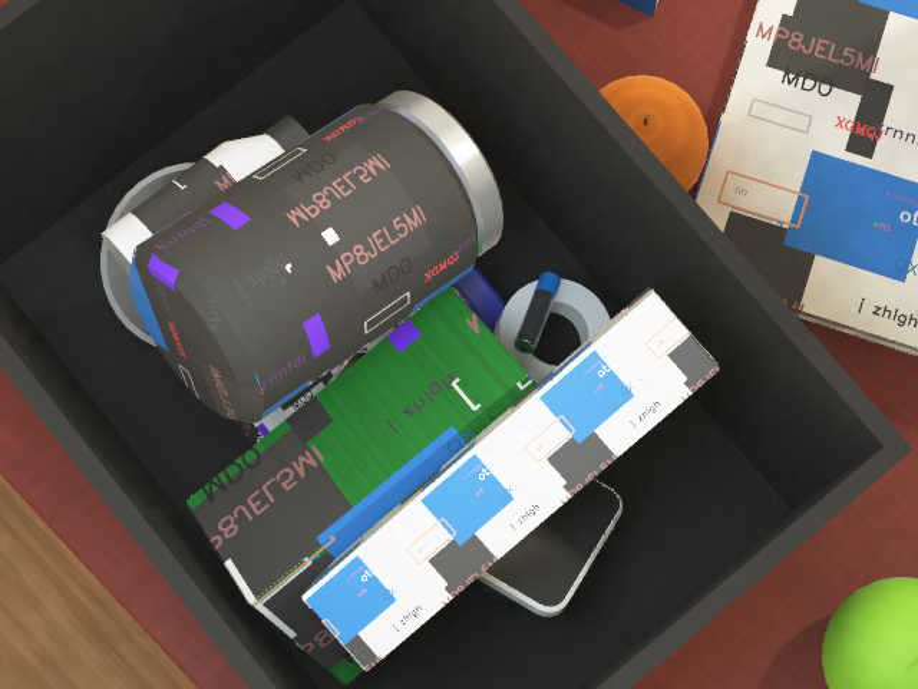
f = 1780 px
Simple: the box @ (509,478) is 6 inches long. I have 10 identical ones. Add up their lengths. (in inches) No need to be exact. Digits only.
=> 60
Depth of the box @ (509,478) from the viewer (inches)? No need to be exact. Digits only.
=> 23
